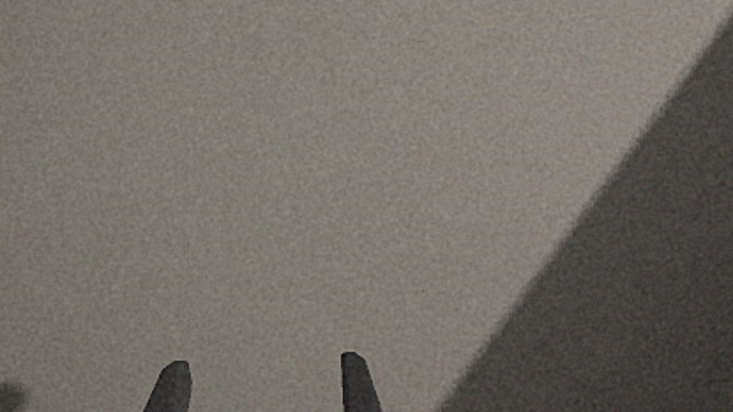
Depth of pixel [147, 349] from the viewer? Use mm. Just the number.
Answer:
165
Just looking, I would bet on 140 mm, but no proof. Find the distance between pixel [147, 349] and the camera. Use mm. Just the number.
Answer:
165
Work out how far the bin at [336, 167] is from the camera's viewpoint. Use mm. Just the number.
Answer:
156
